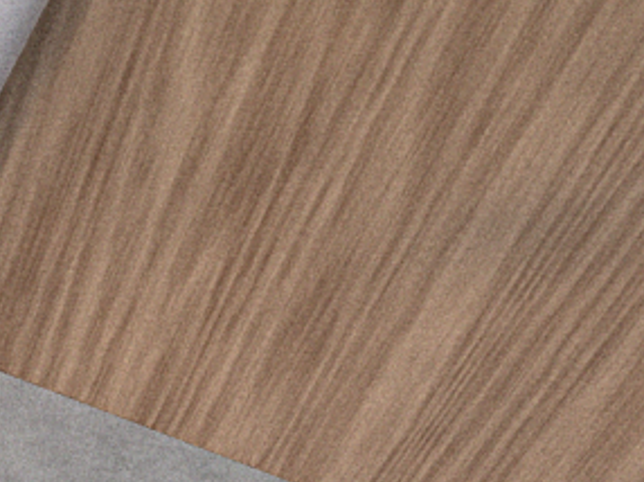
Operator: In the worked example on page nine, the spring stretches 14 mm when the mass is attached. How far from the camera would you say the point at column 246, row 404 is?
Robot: 176 mm.
